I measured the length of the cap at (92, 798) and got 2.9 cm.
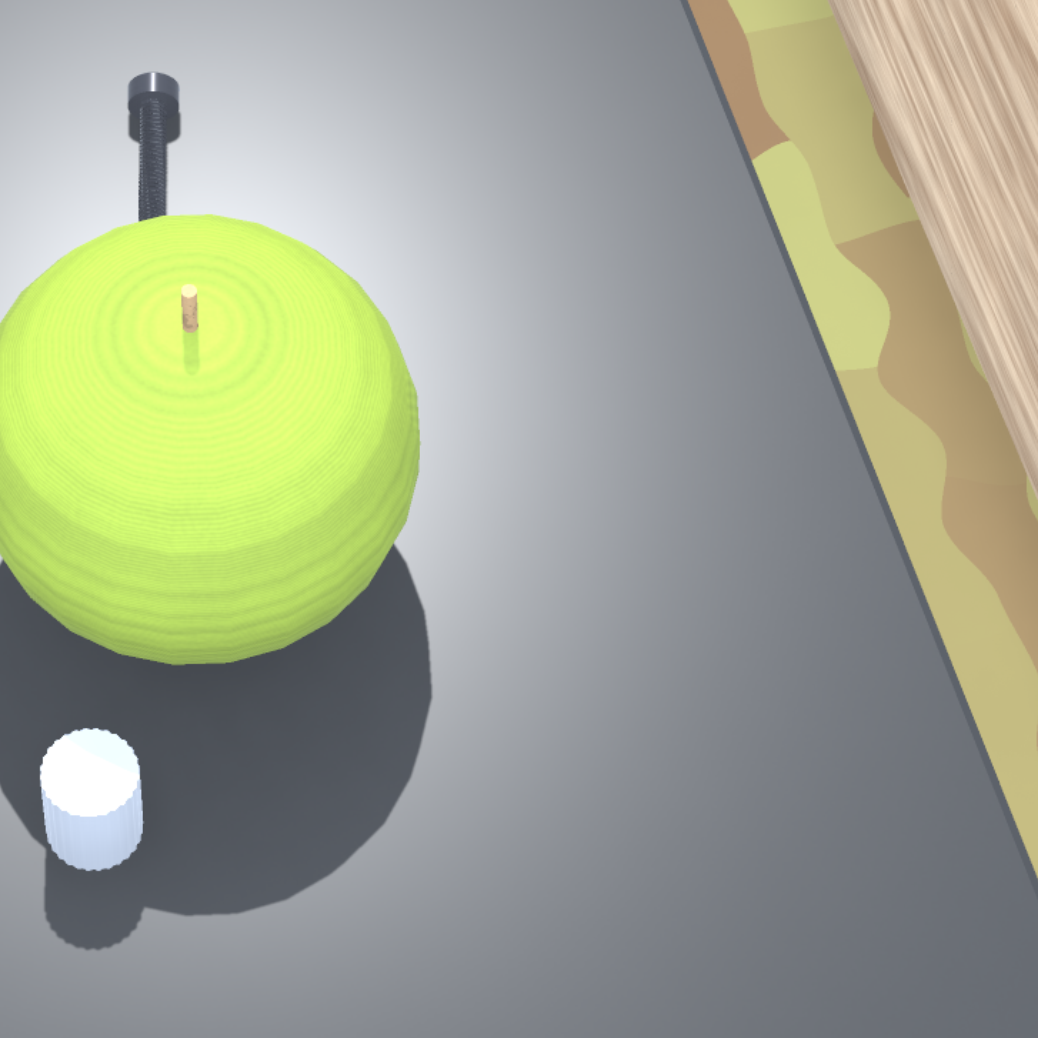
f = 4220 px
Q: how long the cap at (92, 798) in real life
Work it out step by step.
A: Physical span = 2.9 cm (your figure)
So the length is 2.9 cm.
